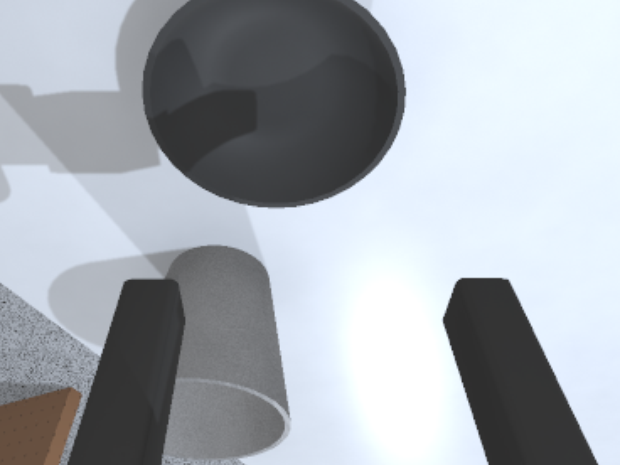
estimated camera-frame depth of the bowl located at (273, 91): 0.214 metres
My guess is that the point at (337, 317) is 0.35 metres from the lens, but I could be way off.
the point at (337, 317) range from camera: 0.342 metres
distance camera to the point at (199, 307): 0.247 metres
